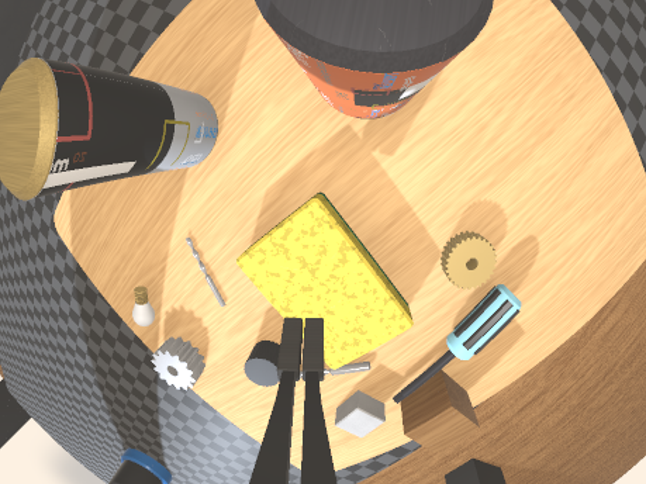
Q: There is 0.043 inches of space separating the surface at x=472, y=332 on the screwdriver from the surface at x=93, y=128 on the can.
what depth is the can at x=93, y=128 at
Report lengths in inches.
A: 3.2 inches
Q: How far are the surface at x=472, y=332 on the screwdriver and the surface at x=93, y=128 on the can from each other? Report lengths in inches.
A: That 0.043 inches doesn't fit this picture. I'd estimate 9.2 inches.
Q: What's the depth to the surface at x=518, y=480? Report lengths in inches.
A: 58.1 inches
